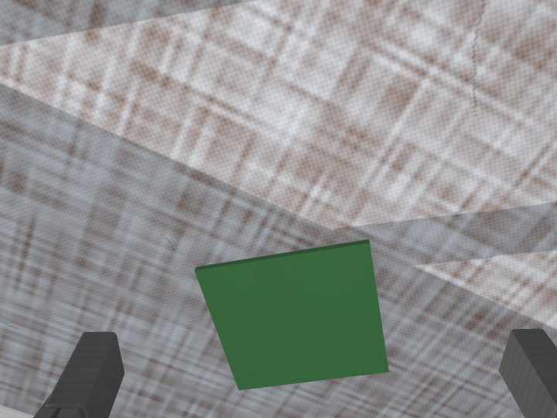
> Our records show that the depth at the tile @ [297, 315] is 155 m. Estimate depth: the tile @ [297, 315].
That 155 m doesn't fit this picture. I'd estimate 155 mm.
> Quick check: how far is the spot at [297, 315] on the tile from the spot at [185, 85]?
81 mm
